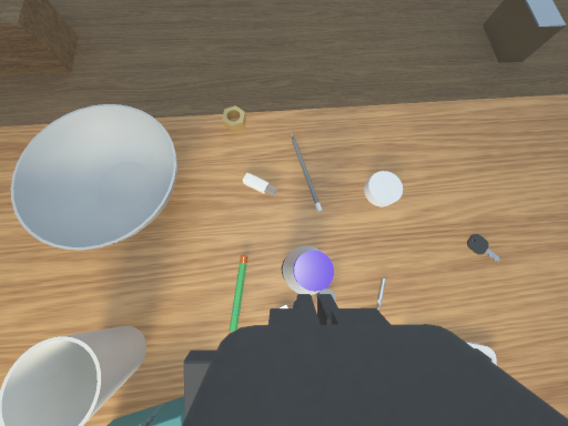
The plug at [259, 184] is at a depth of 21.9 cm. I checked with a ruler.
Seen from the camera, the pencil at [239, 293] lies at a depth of 19.6 cm.
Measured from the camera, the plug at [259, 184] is 21.9 cm away.
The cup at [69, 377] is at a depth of 16 cm.
